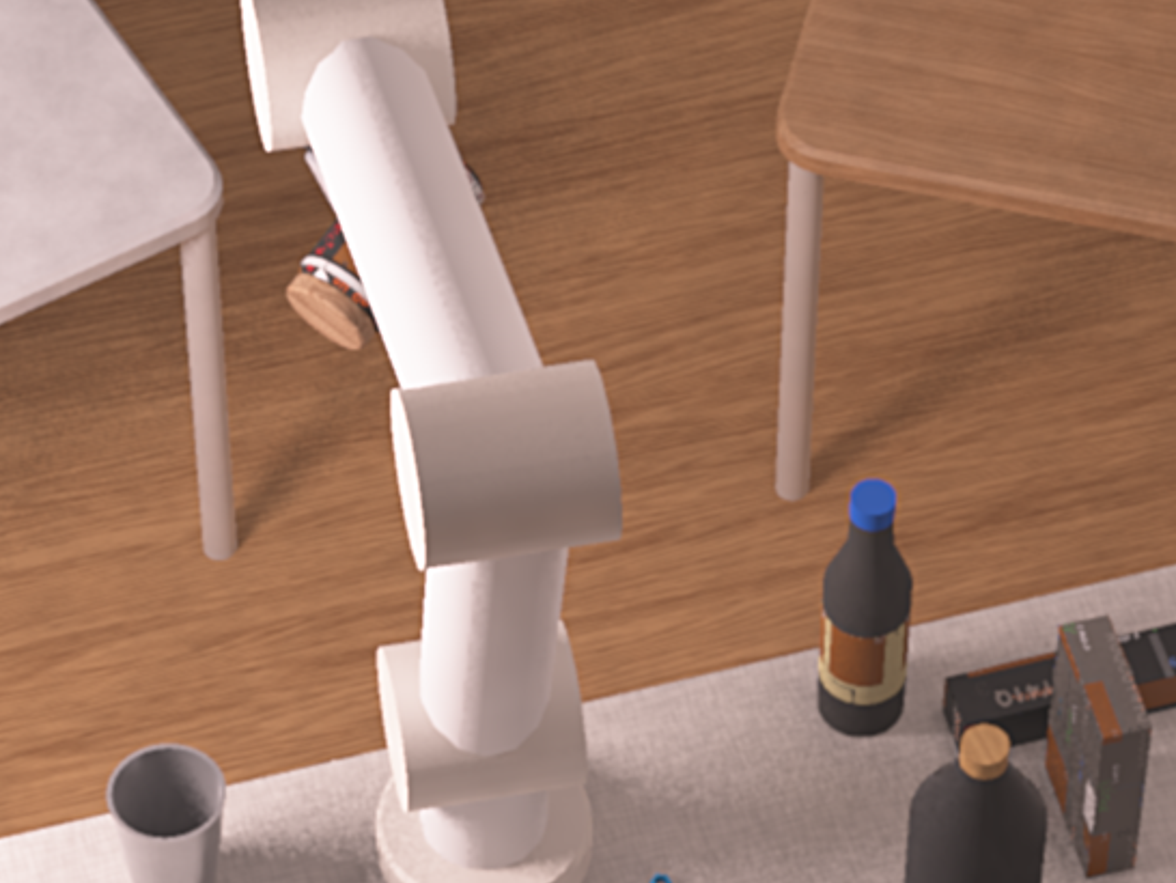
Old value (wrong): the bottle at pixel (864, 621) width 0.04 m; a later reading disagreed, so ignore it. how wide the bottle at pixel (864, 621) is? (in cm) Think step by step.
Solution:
Depth ≈ 419.9 cm
Edges: (821, 605), (909, 611)
Span in pixels = √((909 - 821)² + (611 - 605)²) = 88 px
Focal length ≈ 6310 px
Real span = depth · span in pixels / focal length = 419.9 · 88 / 6310 = 5.9 cm
